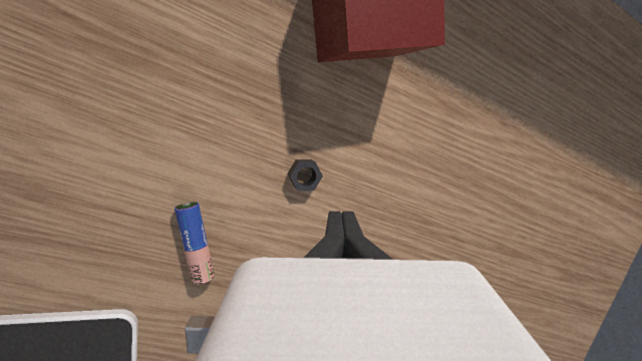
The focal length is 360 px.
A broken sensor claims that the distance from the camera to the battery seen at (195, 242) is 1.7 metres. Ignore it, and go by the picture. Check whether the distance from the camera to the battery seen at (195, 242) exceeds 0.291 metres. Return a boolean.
false
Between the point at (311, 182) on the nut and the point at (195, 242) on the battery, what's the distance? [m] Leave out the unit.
0.082
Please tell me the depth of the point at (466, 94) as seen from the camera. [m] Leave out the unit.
0.266
